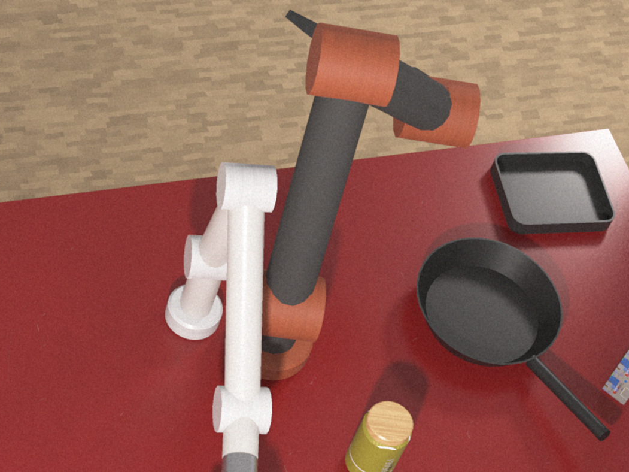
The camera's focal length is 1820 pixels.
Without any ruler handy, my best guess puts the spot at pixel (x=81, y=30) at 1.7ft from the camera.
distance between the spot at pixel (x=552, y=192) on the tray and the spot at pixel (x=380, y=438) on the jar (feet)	2.3
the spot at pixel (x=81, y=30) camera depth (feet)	13.7
